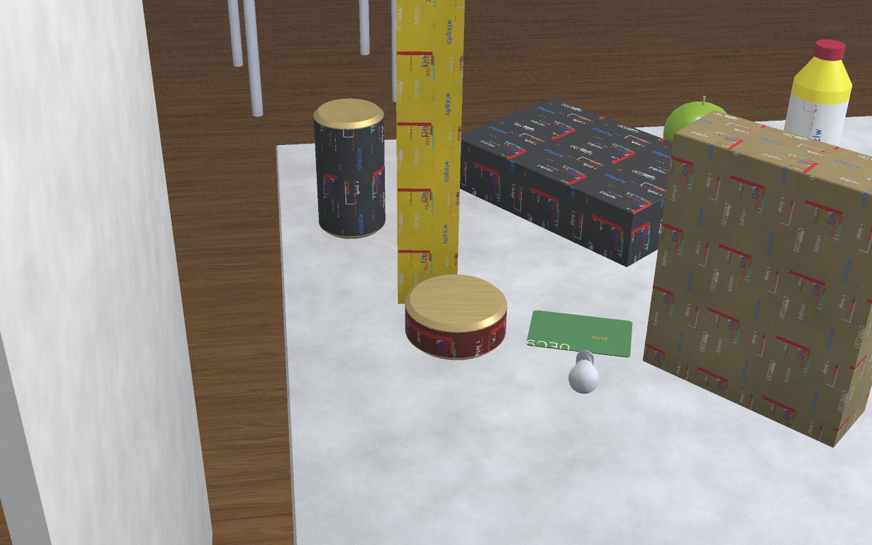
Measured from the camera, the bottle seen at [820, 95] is 113 cm away.
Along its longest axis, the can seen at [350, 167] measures 13 cm.
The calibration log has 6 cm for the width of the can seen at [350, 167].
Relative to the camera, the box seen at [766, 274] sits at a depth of 72 cm.
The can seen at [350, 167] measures 6 cm across.
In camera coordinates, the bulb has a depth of 77 cm.
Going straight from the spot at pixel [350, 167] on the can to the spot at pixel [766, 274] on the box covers 38 cm.
